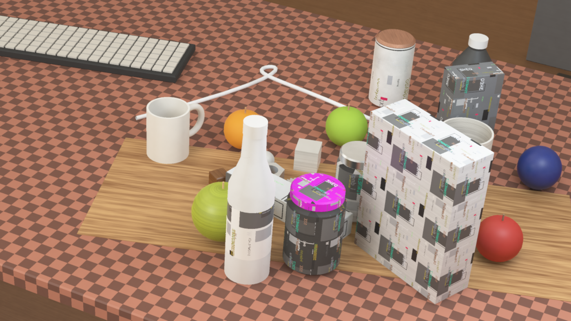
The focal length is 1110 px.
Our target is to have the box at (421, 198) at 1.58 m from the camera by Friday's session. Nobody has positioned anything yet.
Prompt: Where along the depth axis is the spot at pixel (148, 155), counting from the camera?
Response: Roughly 1.69 m.

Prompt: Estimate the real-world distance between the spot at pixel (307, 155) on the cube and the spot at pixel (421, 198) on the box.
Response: Roughly 0.31 m.

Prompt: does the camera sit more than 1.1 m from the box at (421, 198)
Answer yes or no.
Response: Yes.

